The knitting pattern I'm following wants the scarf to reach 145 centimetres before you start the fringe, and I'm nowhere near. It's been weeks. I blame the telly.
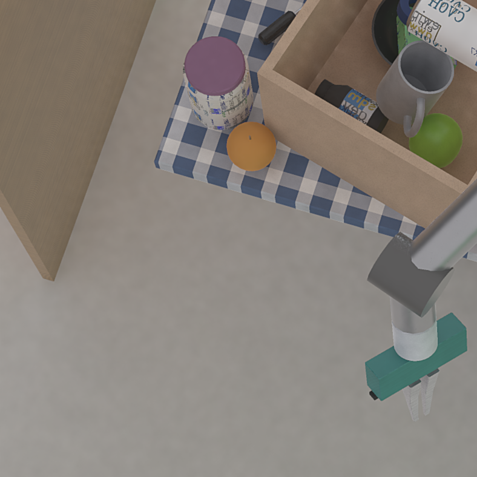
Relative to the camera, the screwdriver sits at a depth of 263 centimetres.
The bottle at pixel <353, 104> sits 257 centimetres from the camera.
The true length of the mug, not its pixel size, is 11 centimetres.
